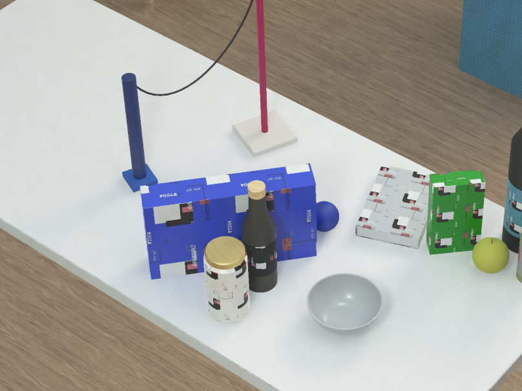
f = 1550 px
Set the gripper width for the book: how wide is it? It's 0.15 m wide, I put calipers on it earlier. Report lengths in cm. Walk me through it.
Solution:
Actual size ≈ 15.0 cm (given)
So the width is 15.0 cm.
